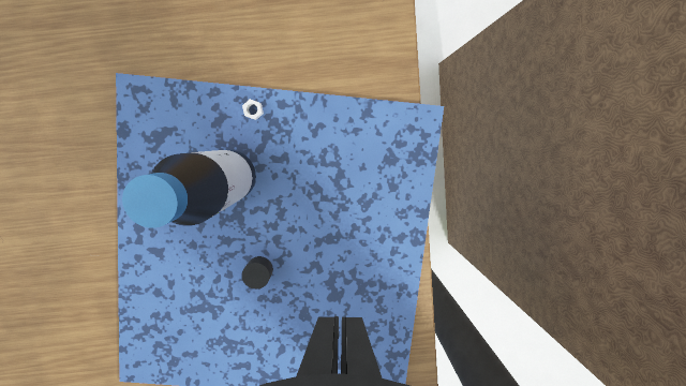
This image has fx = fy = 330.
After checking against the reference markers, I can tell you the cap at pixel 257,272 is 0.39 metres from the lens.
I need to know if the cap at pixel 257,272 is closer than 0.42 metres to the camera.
yes
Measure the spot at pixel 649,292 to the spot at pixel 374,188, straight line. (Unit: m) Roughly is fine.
I get 0.53 metres.
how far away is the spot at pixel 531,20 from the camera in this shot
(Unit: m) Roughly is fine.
Depth: 0.79 metres.
